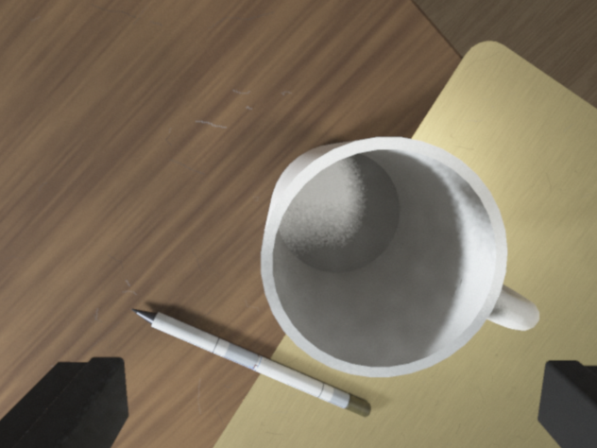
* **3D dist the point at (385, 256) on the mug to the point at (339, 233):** 0.025 m.
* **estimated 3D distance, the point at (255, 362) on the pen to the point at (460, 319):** 0.126 m.
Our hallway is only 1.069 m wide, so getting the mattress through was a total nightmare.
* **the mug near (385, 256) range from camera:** 0.217 m.
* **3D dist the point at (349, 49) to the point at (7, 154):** 0.171 m.
